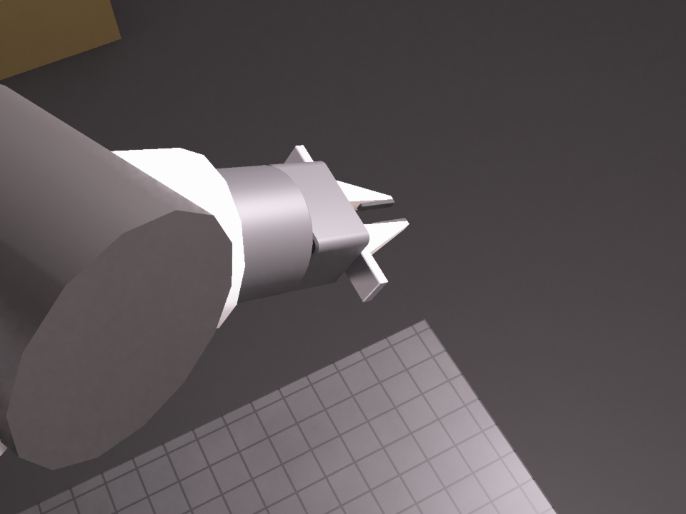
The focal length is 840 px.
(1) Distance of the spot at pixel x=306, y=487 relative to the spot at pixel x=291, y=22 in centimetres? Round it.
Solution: ~160 cm.
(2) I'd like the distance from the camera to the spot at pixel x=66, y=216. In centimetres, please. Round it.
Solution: ~26 cm.
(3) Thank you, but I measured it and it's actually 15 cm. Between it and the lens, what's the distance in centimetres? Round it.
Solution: 15 cm.
